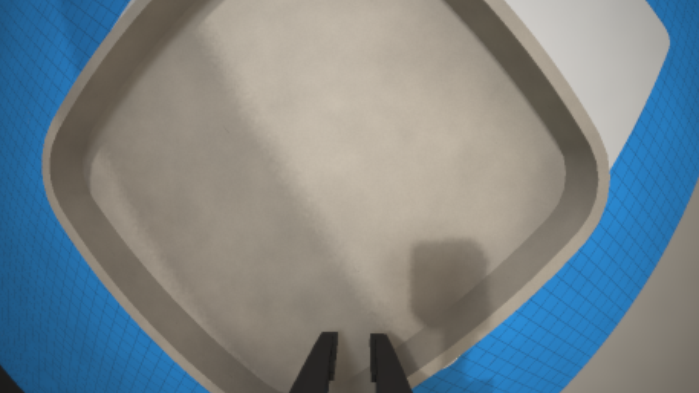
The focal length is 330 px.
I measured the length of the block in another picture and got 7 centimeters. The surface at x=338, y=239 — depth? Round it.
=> Close to 15 centimeters.
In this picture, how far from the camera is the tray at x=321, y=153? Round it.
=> That's 14 centimeters.
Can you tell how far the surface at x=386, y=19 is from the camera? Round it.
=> It's roughly 13 centimeters from the lens.
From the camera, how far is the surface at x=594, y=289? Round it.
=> I'd say 16 centimeters.
